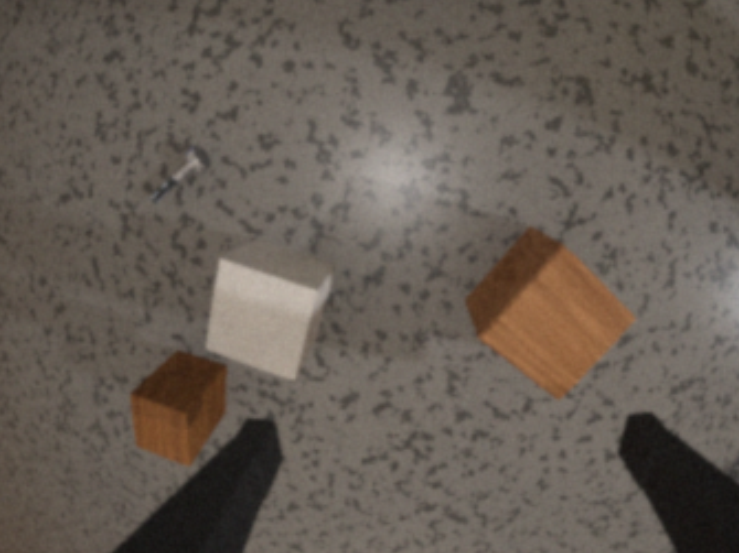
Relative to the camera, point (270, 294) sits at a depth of 113 millimetres.
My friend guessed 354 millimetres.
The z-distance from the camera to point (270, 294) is 113 millimetres.
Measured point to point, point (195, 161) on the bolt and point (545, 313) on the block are 114 millimetres apart.
